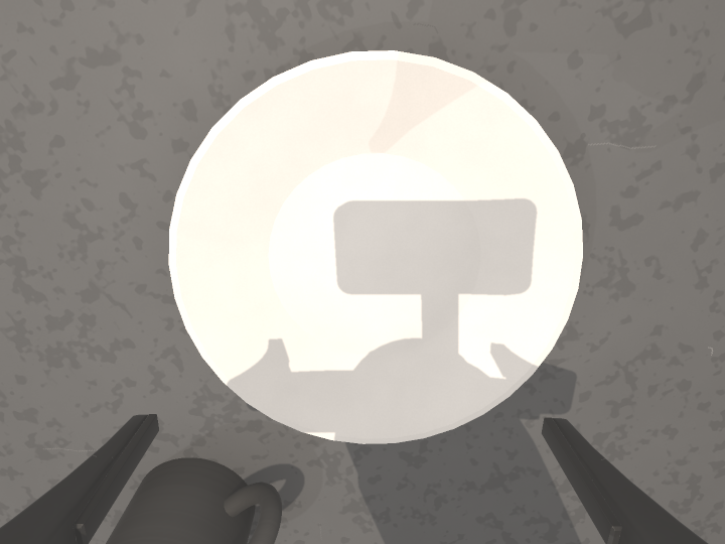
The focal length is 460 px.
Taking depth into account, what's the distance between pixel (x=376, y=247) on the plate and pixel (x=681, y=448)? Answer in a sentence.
The vector from pixel (x=376, y=247) on the plate to pixel (x=681, y=448) has a length of 8 inches.
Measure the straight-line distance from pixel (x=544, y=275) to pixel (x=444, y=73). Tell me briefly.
Between pixel (x=544, y=275) and pixel (x=444, y=73), the distance is 3.7 inches.
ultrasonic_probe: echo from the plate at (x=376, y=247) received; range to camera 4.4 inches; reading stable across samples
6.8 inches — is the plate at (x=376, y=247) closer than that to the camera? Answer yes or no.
yes
